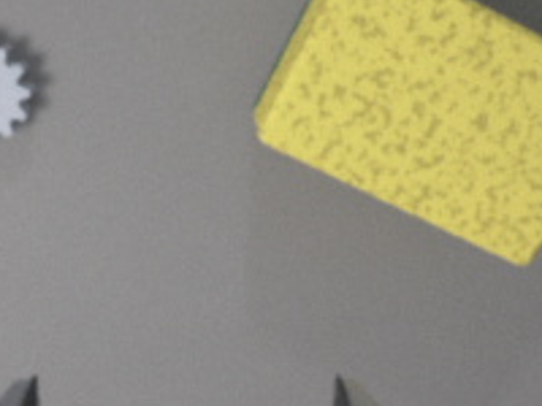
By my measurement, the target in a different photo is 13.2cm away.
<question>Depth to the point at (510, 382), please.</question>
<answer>32.7cm</answer>
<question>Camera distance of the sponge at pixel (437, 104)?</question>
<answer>25cm</answer>
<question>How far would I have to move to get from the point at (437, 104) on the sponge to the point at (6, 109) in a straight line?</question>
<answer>13.5cm</answer>
